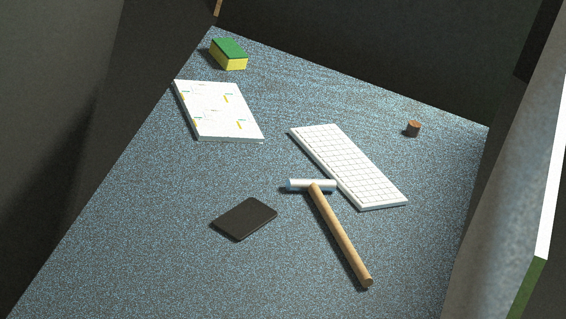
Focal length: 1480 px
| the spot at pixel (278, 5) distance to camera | 12.4 feet |
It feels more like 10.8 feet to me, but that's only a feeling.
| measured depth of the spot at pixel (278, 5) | 12.4 feet |
